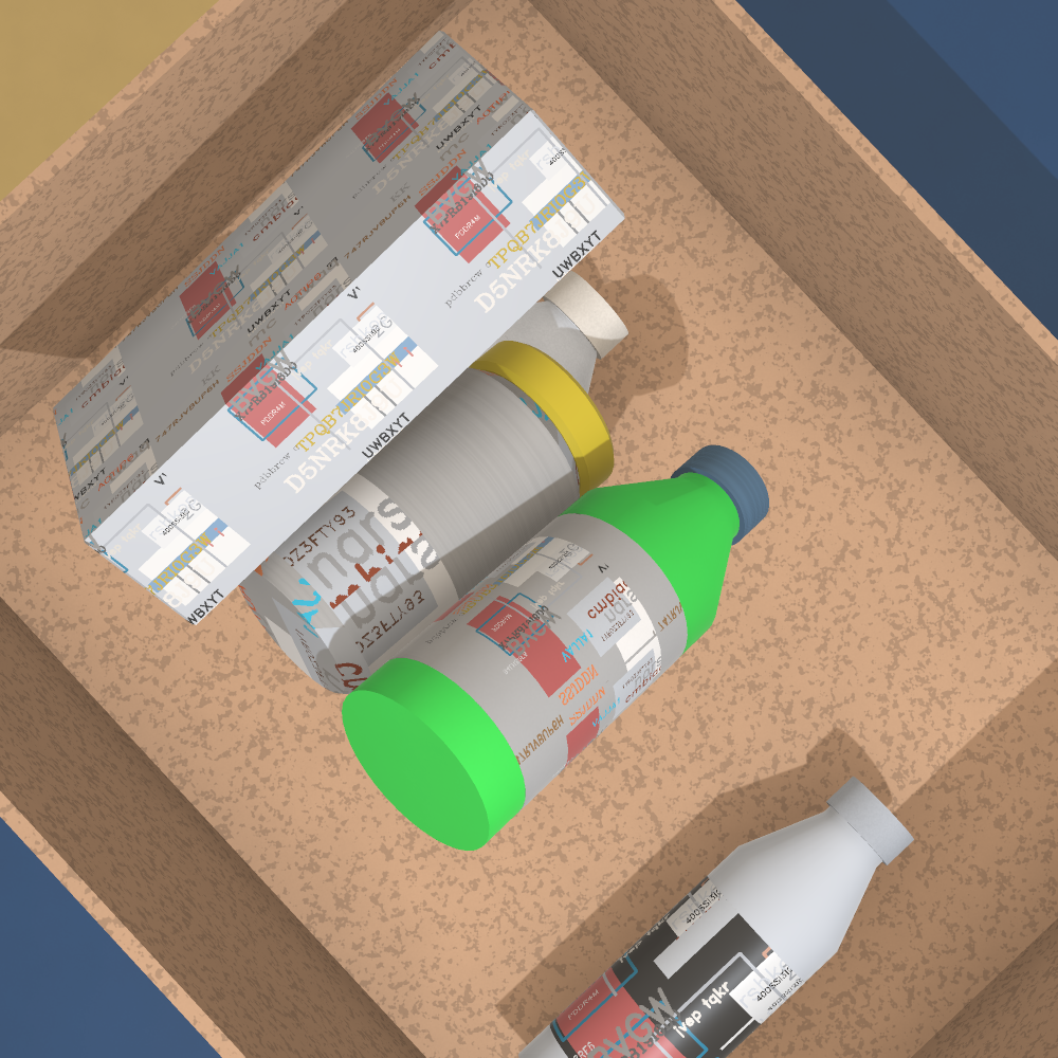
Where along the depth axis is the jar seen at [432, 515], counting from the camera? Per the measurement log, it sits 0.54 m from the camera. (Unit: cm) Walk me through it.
Depth: about 54.0 cm (as stated)
So the depth is 54.0 cm.
